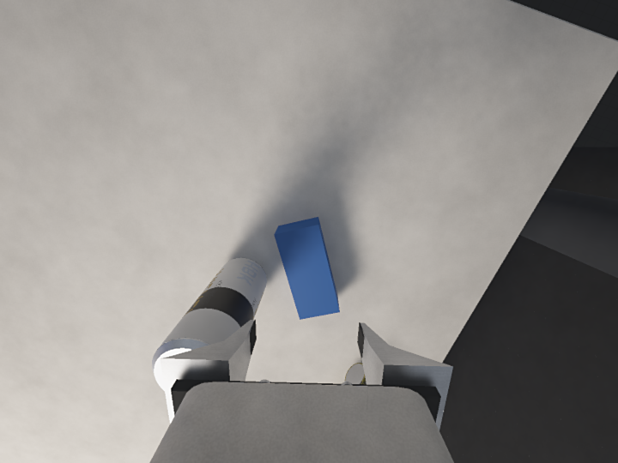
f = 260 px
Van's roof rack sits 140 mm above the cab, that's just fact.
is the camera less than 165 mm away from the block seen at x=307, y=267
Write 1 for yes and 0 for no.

0

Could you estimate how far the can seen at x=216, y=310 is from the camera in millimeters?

194 mm

